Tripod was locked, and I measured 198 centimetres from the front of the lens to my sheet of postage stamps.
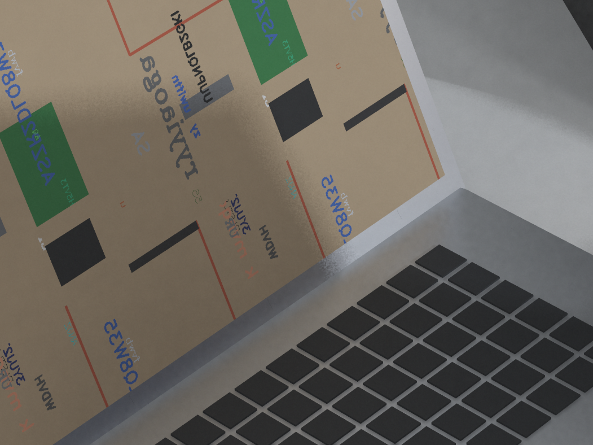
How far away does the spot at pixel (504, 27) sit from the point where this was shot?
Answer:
160 centimetres
